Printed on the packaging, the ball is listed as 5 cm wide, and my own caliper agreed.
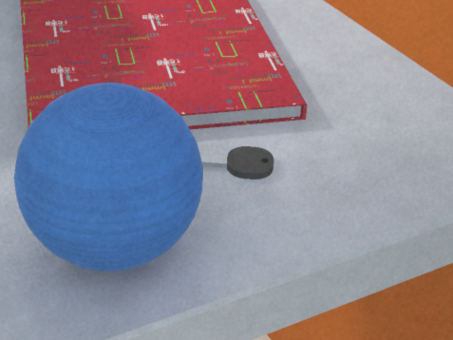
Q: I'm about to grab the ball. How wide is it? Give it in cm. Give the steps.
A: Physical span = 5.0 cm, as given
Answer: 5.0 cm
